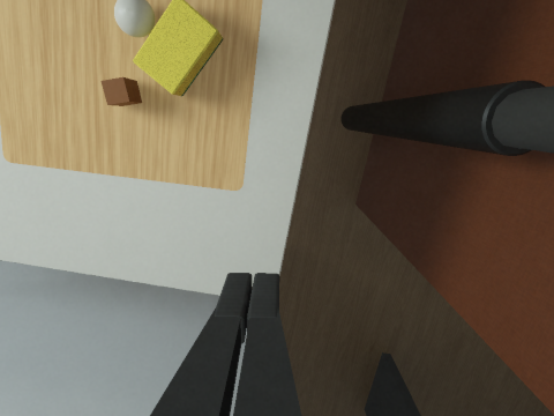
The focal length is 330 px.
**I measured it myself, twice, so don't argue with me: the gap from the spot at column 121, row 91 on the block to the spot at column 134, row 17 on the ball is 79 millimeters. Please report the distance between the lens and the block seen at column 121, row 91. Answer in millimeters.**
372 millimeters

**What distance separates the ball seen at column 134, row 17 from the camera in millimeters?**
350 millimeters

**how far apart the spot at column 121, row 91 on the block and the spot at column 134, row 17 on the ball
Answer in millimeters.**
79 millimeters

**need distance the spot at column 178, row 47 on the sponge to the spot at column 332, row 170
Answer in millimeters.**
1003 millimeters

